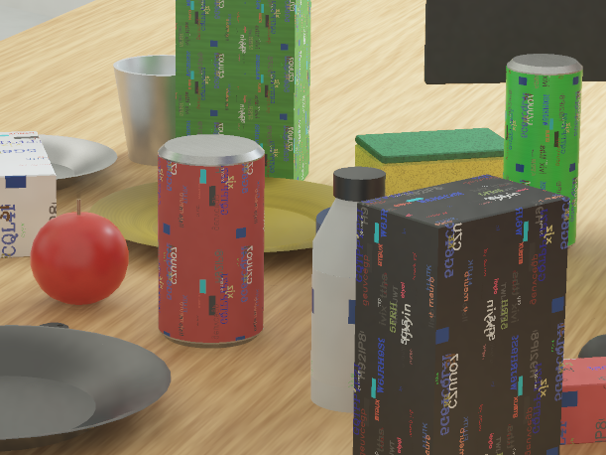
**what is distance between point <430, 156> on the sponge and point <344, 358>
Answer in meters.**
roughly 0.49 m

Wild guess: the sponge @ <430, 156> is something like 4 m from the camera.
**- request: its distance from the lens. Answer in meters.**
roughly 1.96 m

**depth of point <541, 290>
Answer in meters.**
roughly 1.35 m

